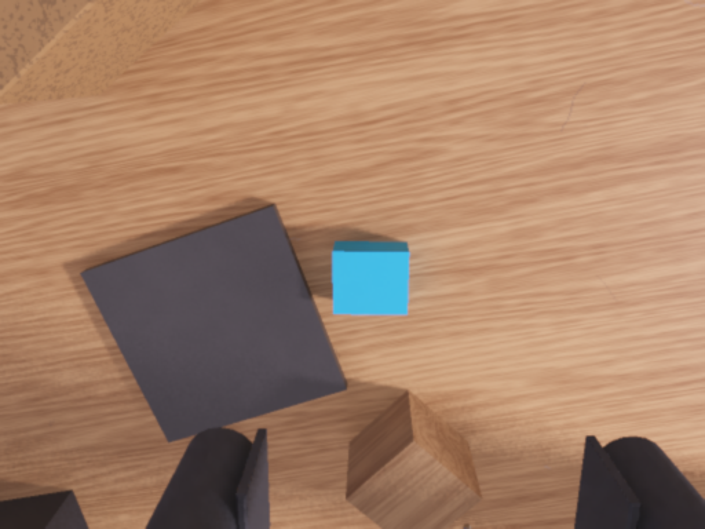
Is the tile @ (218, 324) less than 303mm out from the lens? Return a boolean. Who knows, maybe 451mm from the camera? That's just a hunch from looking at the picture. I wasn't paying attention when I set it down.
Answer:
true
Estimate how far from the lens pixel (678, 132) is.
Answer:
Its depth is about 206mm.
